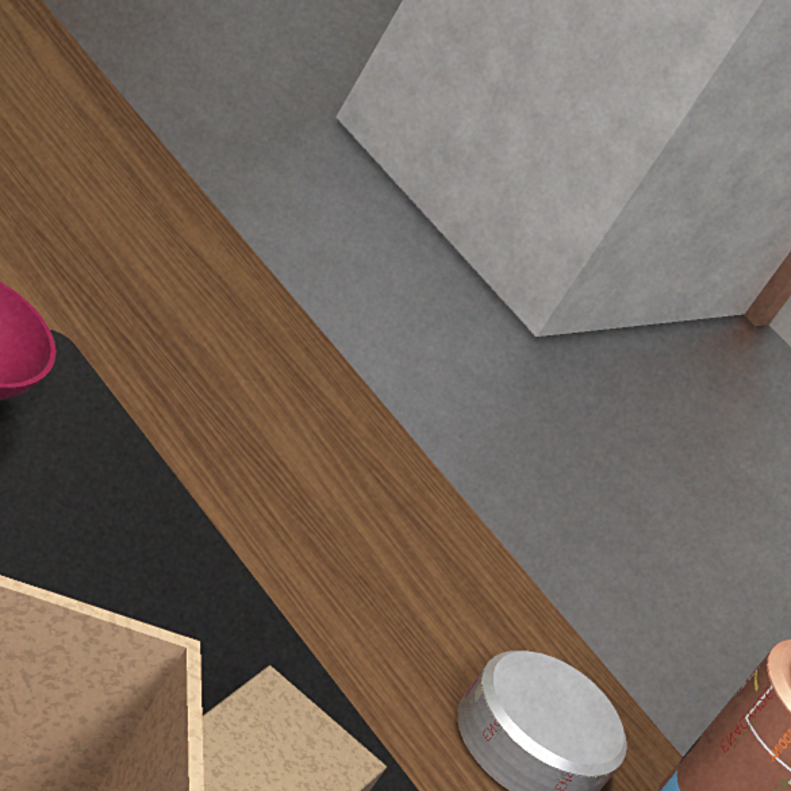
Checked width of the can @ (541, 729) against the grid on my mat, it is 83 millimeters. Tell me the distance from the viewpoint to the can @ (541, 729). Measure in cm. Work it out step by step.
Physical size = 8.3 cm (from the question)
Endpoints: (475, 680), (607, 779)
Apparent size = sqrt((607 - 475)^2 + (779 - 680)^2) = 165 px
Focal length: about 2440 px
Depth = focal length * physical size / apparent size = 2440 * 8.3 / 165 = 122.7 cm
